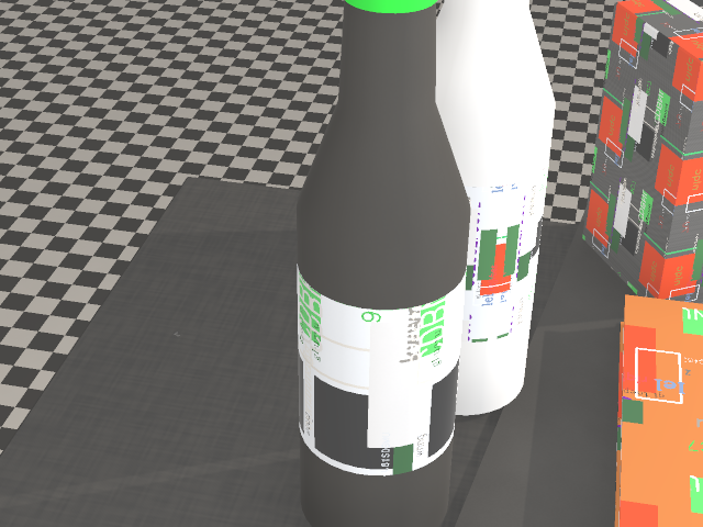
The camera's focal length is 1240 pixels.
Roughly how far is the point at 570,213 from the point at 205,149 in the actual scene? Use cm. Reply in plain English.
As the crow flies, the point at 570,213 to the point at 205,149 is 65.8 centimeters.

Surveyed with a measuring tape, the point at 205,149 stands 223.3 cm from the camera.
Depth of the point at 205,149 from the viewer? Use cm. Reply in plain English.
The camera is separated from the point at 205,149 by 223.3 centimeters.

